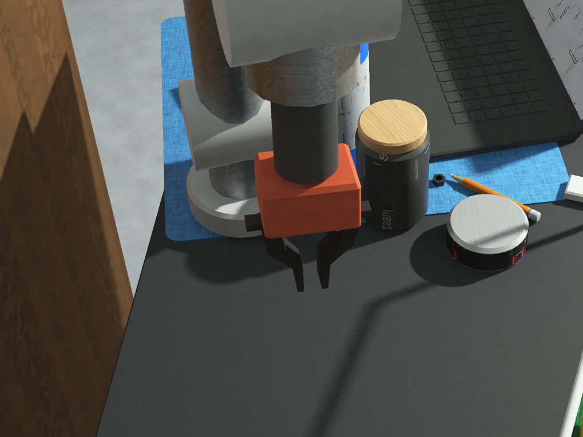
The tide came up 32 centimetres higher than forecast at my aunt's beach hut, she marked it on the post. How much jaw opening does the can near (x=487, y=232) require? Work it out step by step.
Distance from the camera ≈ 128.0 cm
Opposite edges: (446, 230), (527, 235)
Span in pixels = √((527 − 446)² + (235 − 230)²) = 81 px
Focal length ≈ 1250 px
True span = distance from the camera × span in pixels ÷ focal length = 128.0 × 81 ÷ 1250 = 8.3 cm
